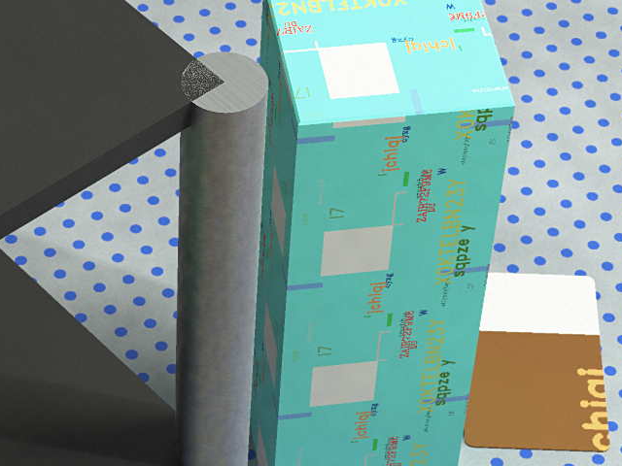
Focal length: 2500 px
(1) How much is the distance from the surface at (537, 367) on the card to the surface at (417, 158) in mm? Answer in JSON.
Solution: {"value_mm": 208}
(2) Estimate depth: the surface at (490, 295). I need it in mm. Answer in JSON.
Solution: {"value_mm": 973}
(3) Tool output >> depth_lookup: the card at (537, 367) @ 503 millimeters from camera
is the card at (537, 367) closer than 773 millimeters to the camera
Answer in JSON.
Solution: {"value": true}
